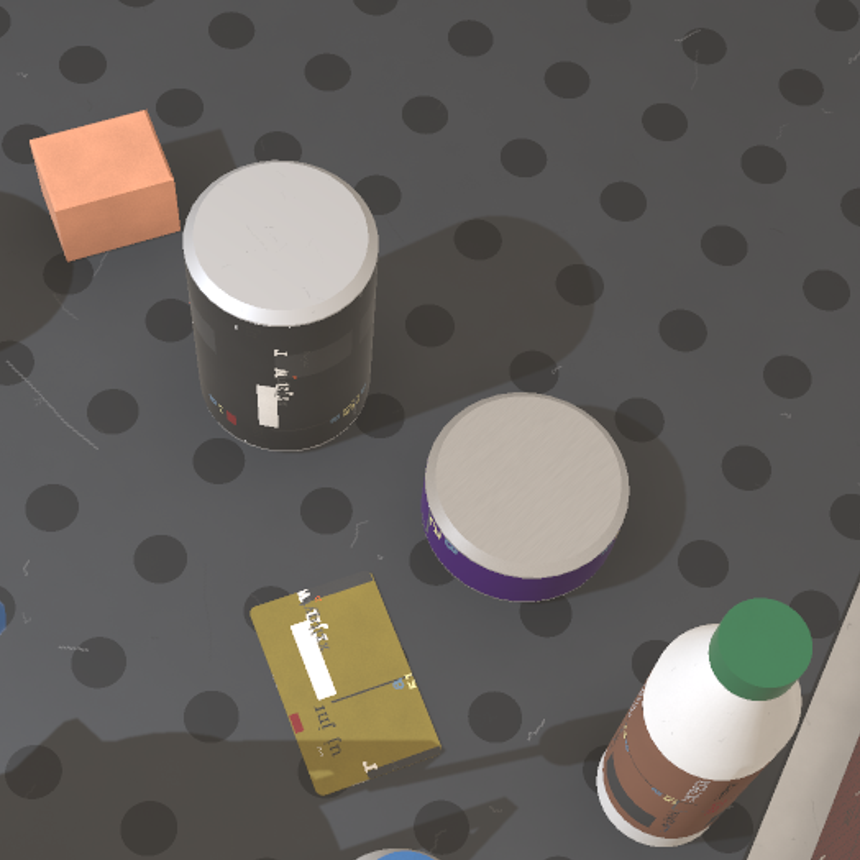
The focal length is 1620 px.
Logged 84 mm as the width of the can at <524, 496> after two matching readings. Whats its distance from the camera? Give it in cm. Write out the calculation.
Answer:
Real size = 8.4 cm, as given
Edge pixels: (422, 497), (627, 497)
Apparent size = 627 − 422 = 205 px
Distance = focal length × real size ÷ apparent size = 1620 × 8.4 ÷ 205 = 66.4 cm
